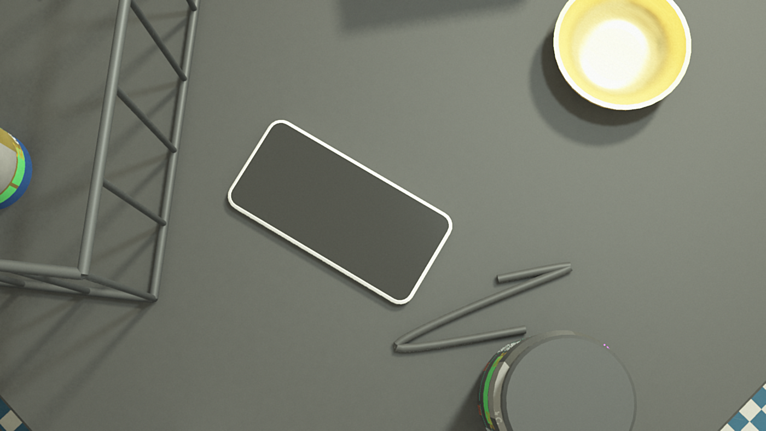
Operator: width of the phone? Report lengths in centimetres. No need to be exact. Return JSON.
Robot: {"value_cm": 7}
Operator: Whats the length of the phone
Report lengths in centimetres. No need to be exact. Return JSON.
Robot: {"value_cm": 15}
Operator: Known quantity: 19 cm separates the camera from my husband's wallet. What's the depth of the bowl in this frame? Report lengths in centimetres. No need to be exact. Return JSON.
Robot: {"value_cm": 73}
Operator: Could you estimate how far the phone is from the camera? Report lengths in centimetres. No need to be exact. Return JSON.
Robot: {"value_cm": 71}
